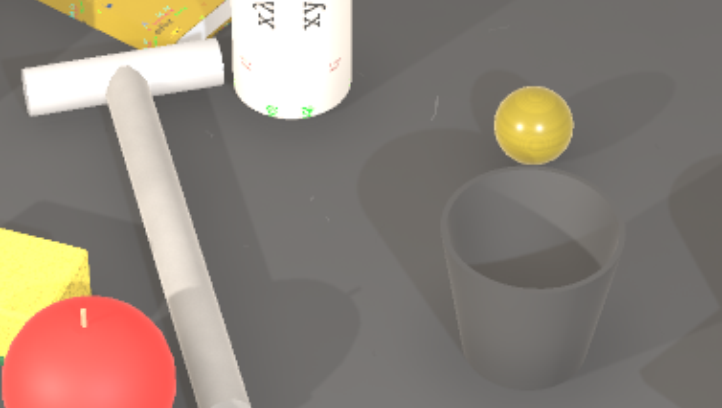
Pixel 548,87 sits 1.48 metres from the camera.
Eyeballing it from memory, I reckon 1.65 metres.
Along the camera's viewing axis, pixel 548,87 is 1.48 metres out.
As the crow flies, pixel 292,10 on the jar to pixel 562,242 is 0.2 metres.
